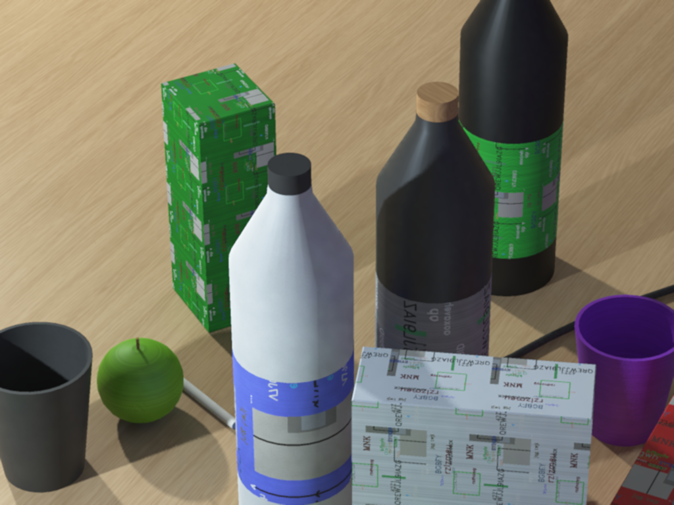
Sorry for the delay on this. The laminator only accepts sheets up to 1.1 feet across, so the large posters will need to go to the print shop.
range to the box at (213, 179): 6 feet
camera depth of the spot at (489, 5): 6 feet
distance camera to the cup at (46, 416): 6 feet
